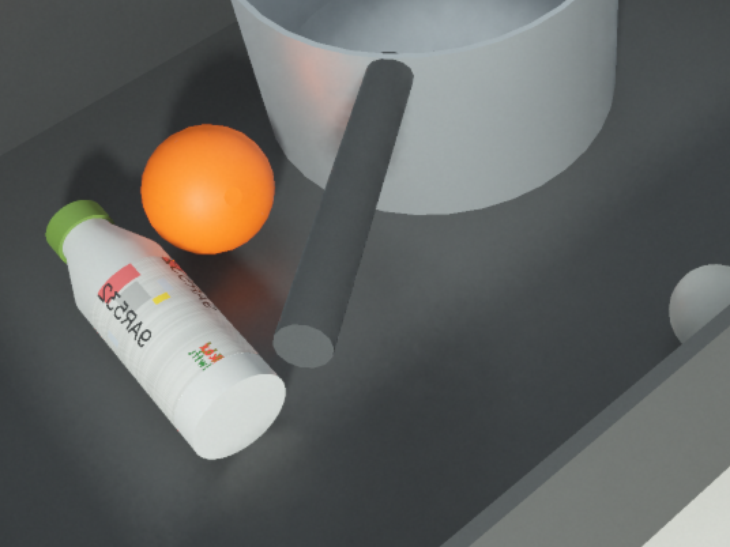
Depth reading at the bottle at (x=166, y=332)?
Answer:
587 millimeters
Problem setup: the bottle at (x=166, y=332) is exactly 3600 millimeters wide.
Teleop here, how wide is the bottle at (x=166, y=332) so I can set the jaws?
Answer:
Roughly 45 millimeters. The 3600 millimeters figure must have the wrong number or unit.
